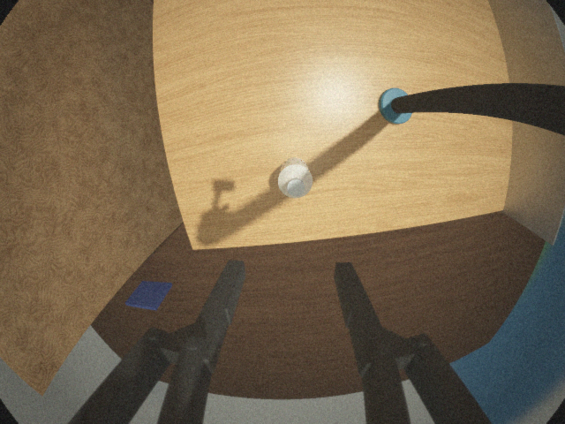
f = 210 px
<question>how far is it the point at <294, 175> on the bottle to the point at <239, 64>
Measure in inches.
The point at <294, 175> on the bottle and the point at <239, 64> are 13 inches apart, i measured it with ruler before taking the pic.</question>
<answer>13 inches</answer>
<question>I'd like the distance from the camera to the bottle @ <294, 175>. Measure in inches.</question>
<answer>about 15.8 inches</answer>
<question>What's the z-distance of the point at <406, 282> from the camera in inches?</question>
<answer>about 74.5 inches</answer>
